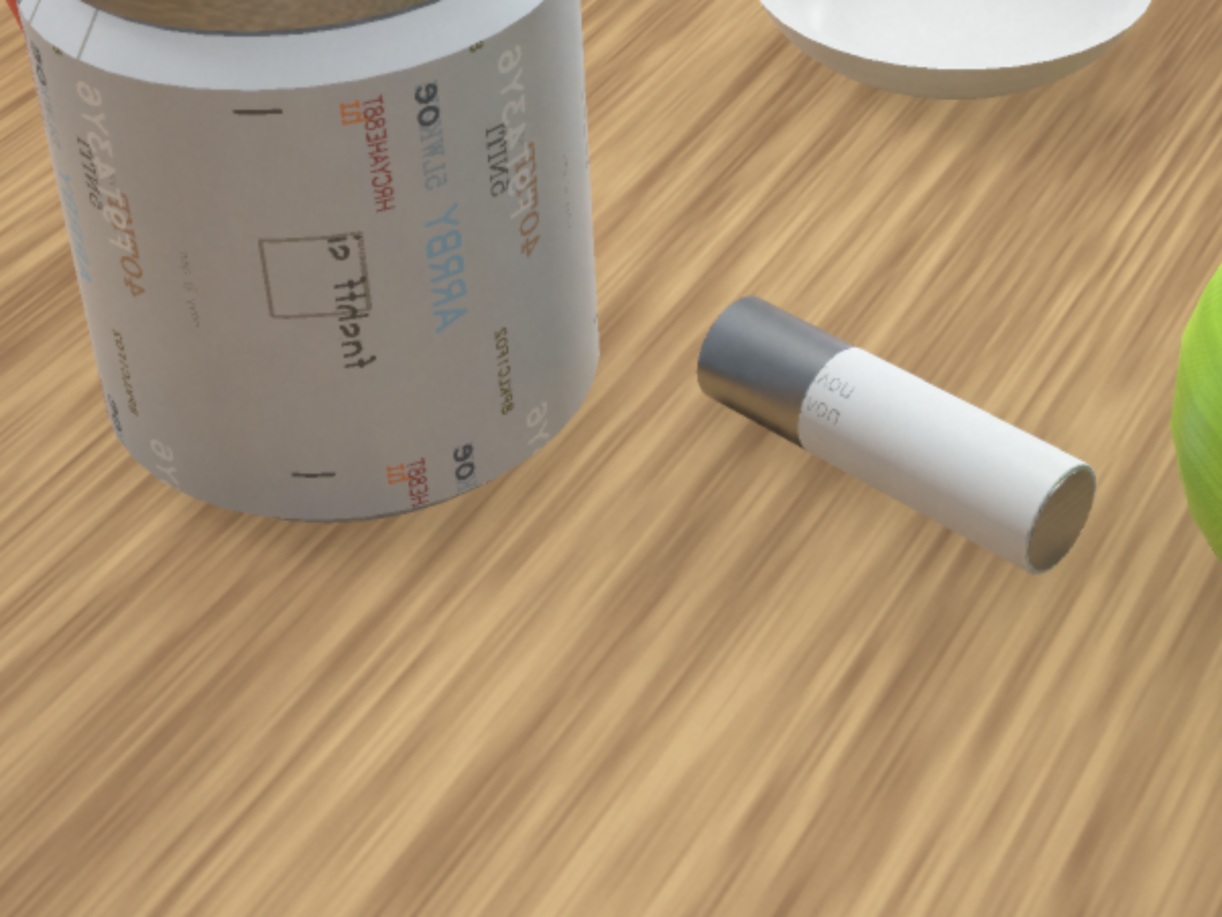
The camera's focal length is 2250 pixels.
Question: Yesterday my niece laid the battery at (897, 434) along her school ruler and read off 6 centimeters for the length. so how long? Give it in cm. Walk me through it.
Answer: True span ~ 6.0 cm (given)
No estimate is needed, so the answer is 6.0 cm.
